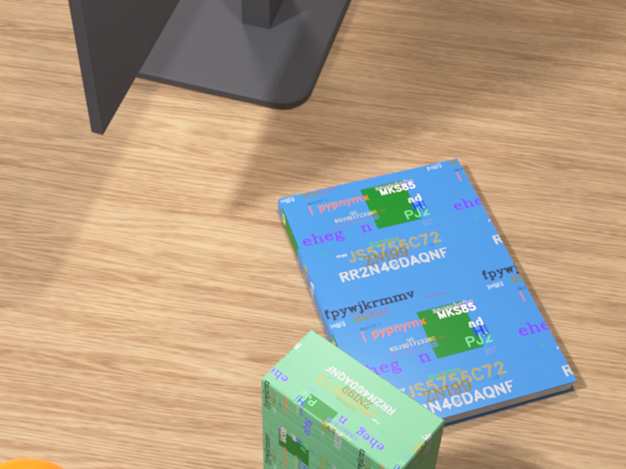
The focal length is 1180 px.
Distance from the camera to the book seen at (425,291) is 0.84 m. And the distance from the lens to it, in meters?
0.84 m
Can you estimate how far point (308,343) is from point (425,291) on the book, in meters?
0.24 m
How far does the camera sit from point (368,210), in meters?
0.89 m
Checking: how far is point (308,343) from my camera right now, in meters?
0.61 m
